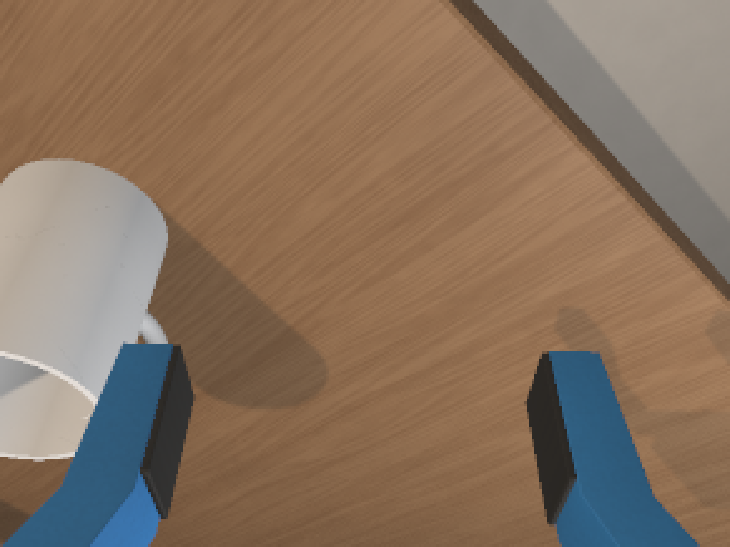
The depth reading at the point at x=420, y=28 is 25 centimeters.
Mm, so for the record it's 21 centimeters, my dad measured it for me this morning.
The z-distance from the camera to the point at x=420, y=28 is 21 centimeters.
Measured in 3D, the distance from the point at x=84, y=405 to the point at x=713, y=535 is 43 centimeters.
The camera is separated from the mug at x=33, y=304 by 21 centimeters.
